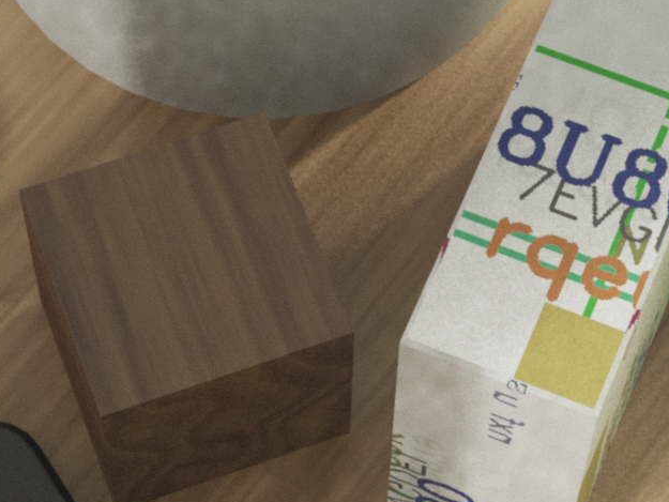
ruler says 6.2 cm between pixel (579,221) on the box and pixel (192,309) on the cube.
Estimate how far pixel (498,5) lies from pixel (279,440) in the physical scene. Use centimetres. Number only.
9.2
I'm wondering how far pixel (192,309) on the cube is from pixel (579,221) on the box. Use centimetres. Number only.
6.2
